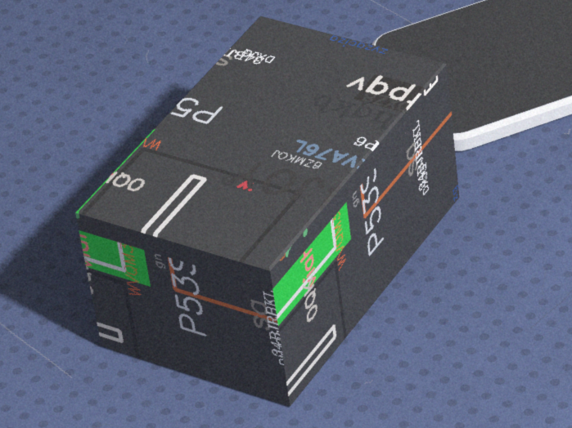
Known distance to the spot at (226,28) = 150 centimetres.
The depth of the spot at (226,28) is 150 centimetres.
